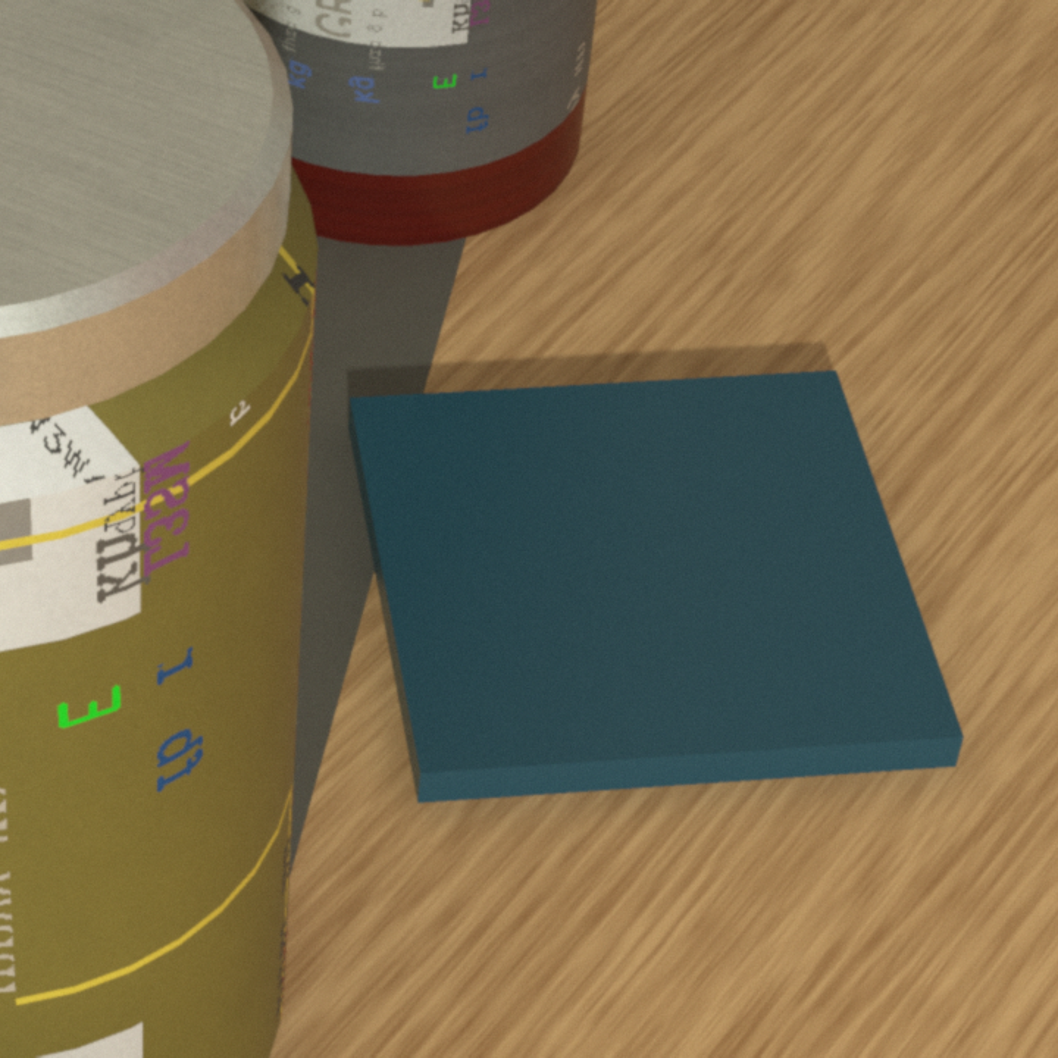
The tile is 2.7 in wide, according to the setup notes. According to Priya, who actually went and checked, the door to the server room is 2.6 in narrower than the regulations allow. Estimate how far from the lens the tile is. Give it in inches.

16.4 in

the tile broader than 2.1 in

Yes

